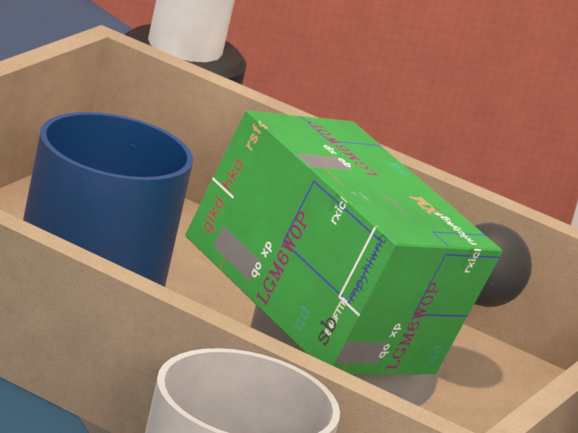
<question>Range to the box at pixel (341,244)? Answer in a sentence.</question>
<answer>The box at pixel (341,244) is at a depth of 115 centimetres.</answer>
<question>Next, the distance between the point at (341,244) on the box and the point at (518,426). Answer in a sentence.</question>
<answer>Between the point at (341,244) on the box and the point at (518,426), the distance is 11.6 centimetres.</answer>
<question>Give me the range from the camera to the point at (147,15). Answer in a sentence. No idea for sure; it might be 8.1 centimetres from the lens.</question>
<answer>The range from the camera to the point at (147,15) is 353.1 centimetres.</answer>
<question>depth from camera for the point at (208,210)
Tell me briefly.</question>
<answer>The point at (208,210) is at a depth of 121.1 centimetres.</answer>
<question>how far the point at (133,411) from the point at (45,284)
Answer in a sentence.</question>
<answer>Measured in 3D, the distance from the point at (133,411) to the point at (45,284) is 7.2 centimetres.</answer>
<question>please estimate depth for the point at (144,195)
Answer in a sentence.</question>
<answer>The z-distance from the camera to the point at (144,195) is 122.7 centimetres.</answer>
